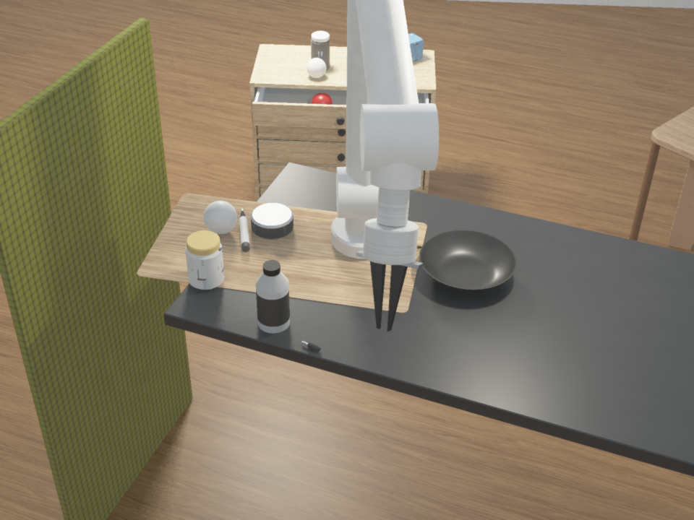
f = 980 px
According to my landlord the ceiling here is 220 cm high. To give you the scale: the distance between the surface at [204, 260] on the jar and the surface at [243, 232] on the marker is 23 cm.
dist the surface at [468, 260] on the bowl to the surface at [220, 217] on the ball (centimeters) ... 62
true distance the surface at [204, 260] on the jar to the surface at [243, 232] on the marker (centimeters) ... 23
